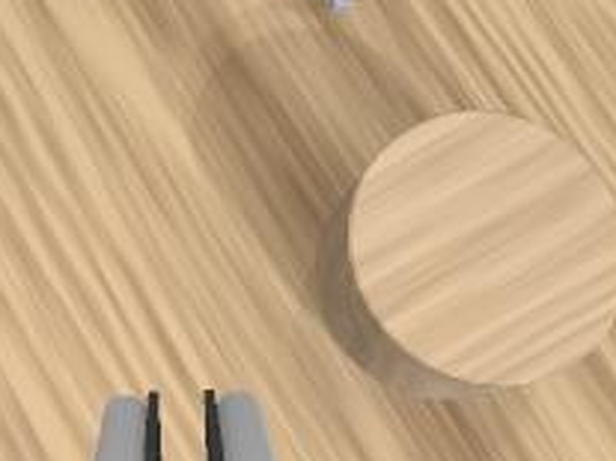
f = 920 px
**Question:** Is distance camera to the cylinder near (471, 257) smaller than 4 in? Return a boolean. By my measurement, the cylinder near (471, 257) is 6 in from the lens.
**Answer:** false

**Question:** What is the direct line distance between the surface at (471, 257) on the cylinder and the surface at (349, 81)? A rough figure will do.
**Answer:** I get 2 in.

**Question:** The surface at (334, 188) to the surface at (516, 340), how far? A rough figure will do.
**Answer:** Straight line: 2 in.

